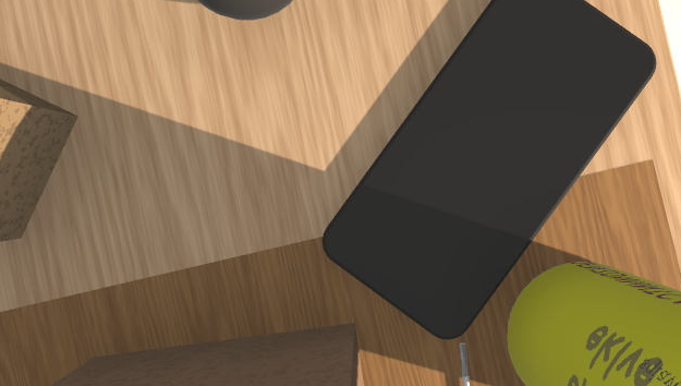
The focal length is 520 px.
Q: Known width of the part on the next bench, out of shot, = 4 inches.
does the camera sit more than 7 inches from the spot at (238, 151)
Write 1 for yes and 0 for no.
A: 1
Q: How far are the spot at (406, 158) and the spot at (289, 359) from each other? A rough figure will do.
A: 4 inches
